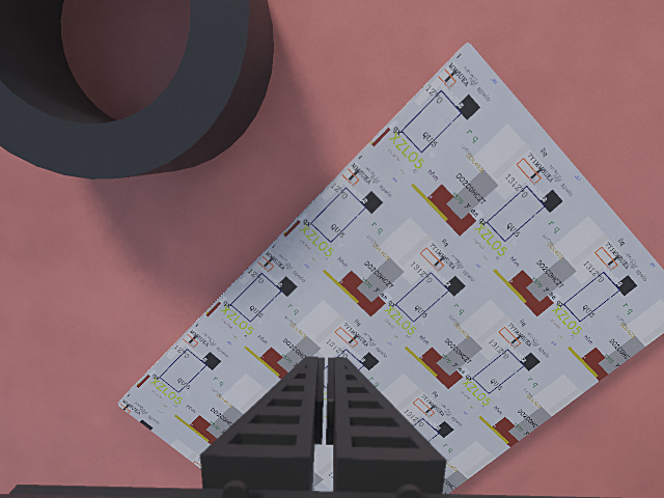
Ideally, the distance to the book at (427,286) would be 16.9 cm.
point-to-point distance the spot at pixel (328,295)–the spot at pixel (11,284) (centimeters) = 16.7
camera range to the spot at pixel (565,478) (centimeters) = 22.5
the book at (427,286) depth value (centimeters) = 18.7
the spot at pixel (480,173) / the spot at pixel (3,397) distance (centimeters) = 28.4
